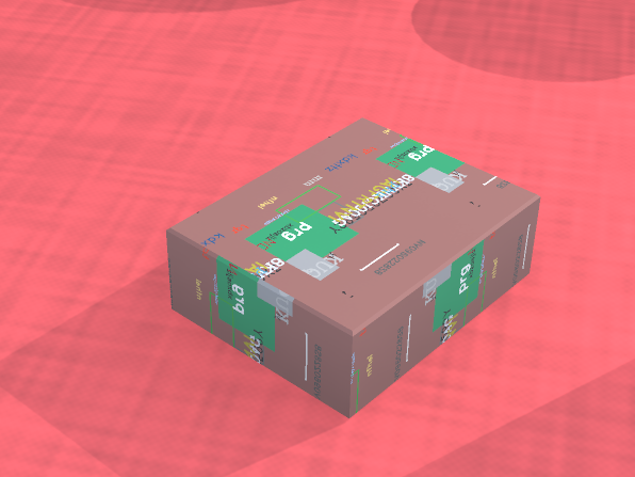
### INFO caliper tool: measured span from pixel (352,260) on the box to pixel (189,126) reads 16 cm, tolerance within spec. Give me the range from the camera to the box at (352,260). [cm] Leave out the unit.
37.7

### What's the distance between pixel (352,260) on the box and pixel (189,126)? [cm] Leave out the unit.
16

